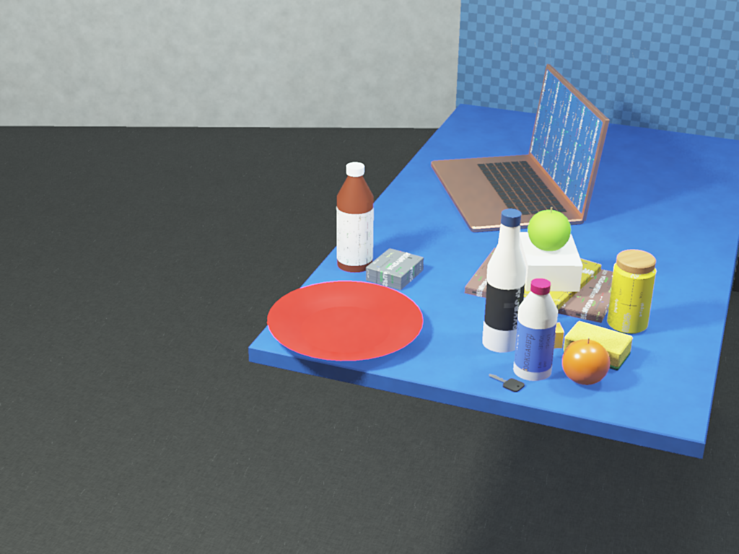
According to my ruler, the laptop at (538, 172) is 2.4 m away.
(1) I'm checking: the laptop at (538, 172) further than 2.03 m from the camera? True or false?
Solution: true
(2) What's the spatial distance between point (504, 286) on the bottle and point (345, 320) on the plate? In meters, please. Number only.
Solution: 0.29
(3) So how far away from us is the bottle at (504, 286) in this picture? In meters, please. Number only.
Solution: 1.73
